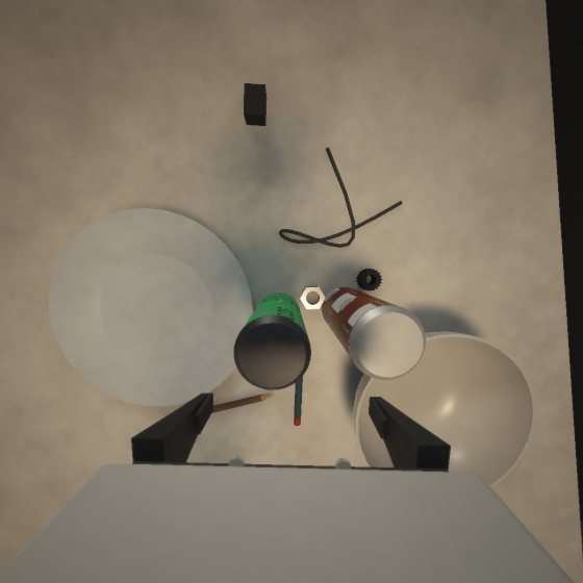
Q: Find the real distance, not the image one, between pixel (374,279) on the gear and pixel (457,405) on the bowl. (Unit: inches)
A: 7.7 in
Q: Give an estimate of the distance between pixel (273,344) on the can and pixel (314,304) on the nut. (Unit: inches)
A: 5.1 in
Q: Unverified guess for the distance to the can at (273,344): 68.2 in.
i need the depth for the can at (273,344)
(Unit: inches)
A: 6.1 in
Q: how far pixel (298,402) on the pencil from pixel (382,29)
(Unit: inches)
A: 17.1 in
